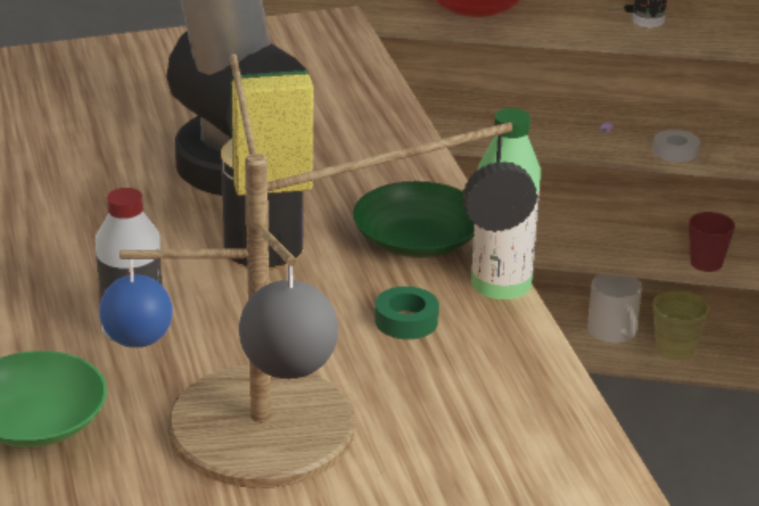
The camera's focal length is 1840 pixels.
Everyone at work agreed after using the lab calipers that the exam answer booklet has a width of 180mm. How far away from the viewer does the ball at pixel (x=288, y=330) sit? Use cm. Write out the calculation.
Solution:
Real span ≈ 6.5 cm
Opposite edges: (239, 329), (338, 329)
Span in pixels = 338 − 239 = 99 px
Distance from the camera = focal length × real span ÷ span in pixels = 1840 × 6.5 ÷ 99 = 120.8 cm
